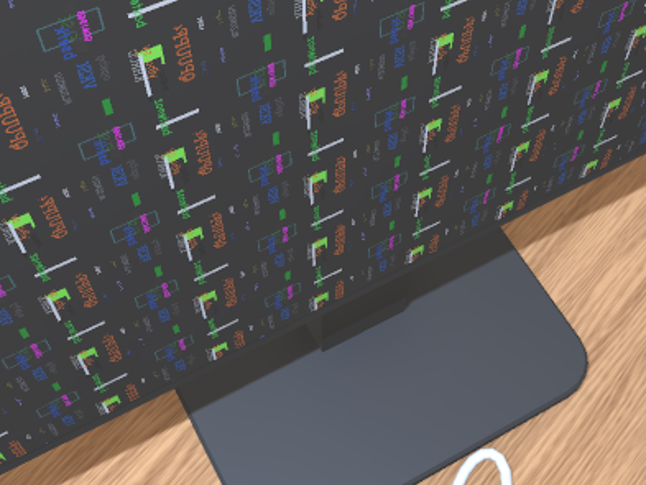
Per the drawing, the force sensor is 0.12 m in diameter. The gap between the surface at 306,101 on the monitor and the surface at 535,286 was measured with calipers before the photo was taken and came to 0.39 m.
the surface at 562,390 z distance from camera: 0.797 m
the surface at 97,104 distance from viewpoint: 0.437 m
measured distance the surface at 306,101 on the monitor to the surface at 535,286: 0.39 m
